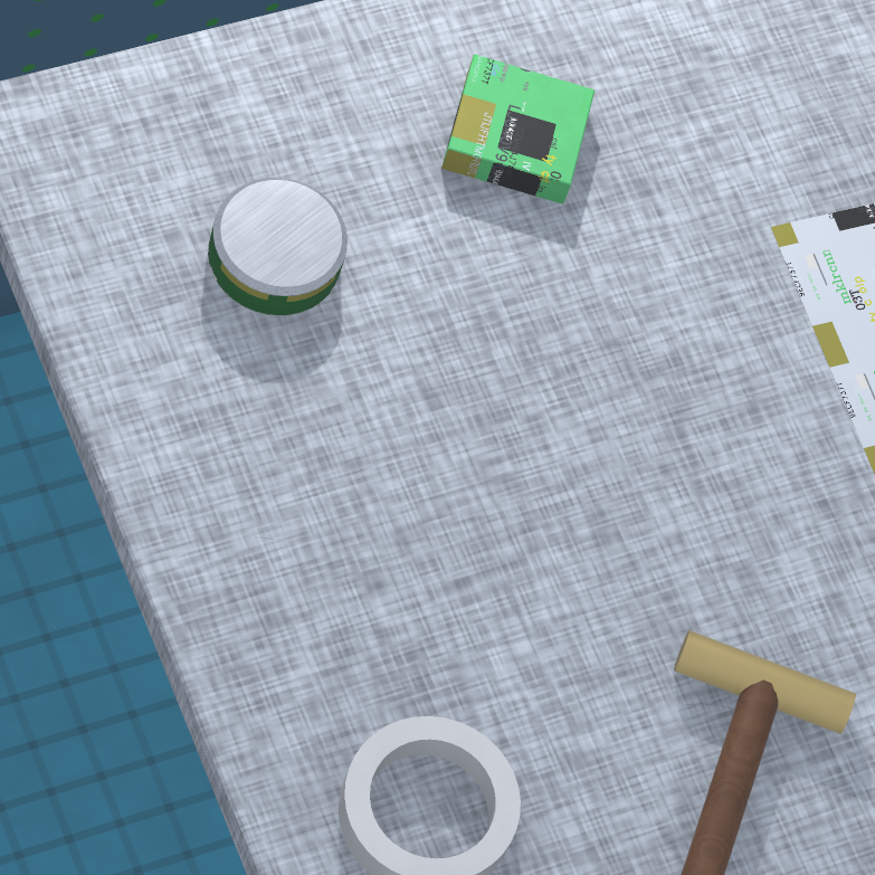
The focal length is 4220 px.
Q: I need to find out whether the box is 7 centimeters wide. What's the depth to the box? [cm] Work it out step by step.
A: Actual span ~ 8.3 cm
Edges: (457, 111), (580, 147)
Span in pixels = sqrt((580 - 457)**2 + (147 - 111)**2) = 128 px
Depth = focal length * actual span / span in pixels = 4220 * 8.3 / 128 = 273.6 cm
